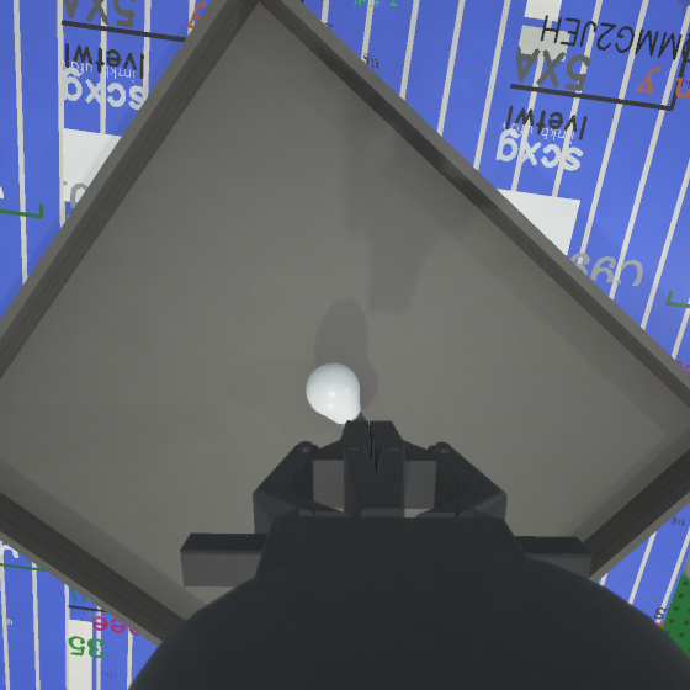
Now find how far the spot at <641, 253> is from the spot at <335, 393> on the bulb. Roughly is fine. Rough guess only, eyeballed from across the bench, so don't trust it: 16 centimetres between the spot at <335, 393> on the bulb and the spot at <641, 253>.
15 centimetres
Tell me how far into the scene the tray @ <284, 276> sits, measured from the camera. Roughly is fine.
16 centimetres
